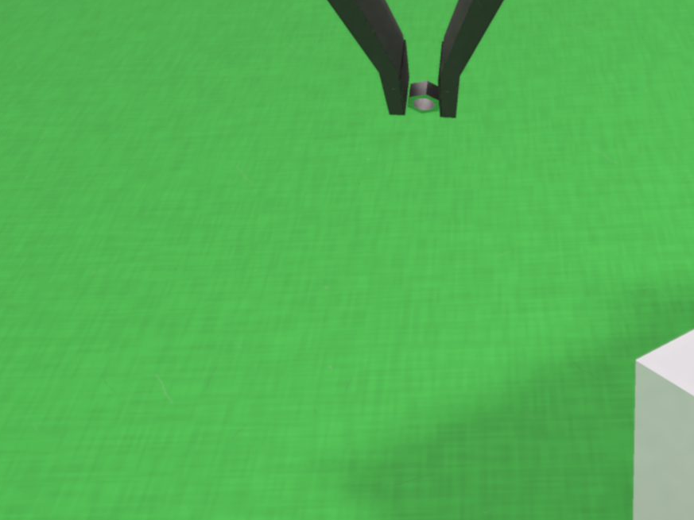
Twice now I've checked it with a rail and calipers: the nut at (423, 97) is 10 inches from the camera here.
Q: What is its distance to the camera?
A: 10 inches
